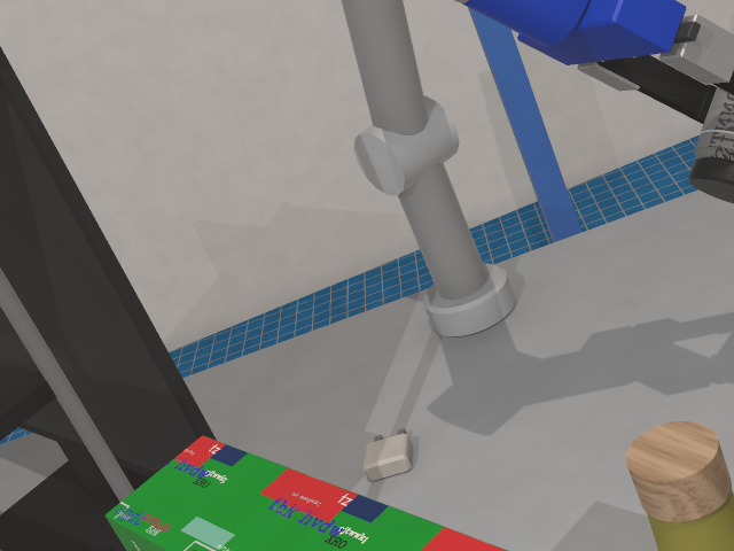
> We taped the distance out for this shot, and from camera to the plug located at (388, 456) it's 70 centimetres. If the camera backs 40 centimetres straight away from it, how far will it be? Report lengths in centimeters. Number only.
110
